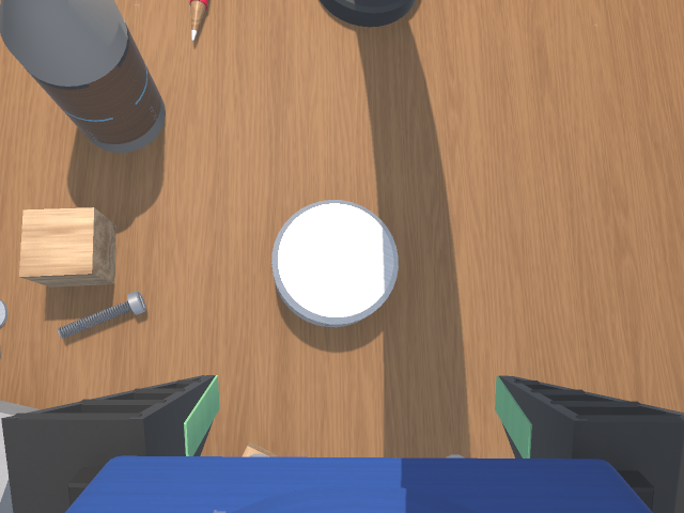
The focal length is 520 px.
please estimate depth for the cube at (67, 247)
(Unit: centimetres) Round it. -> 32 centimetres.
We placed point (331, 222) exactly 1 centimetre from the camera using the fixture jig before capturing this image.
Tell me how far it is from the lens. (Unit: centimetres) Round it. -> It looks closer to 35 centimetres, so I'd double-check that 1 centimetre.
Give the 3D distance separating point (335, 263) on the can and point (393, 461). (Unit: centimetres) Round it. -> 26 centimetres.
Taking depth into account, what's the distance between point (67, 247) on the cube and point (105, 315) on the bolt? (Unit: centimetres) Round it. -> 5 centimetres.
